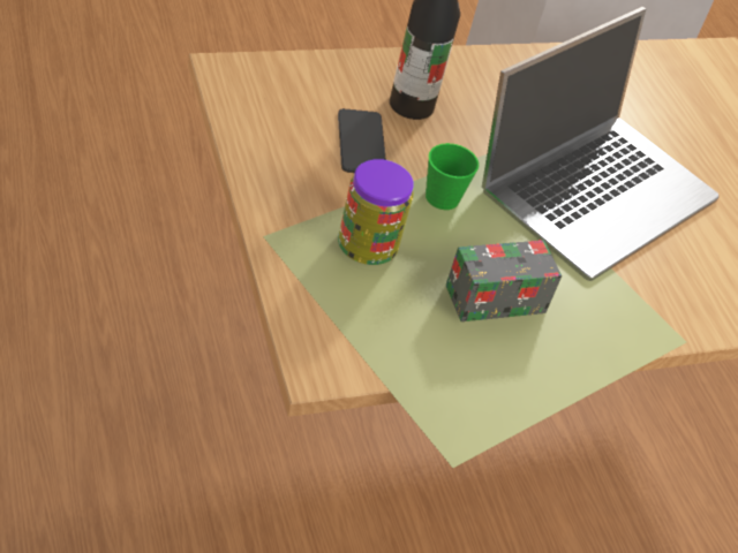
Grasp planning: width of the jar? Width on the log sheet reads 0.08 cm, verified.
It looks closer to 0.08 m, so I'd double-check that 0.08 cm.
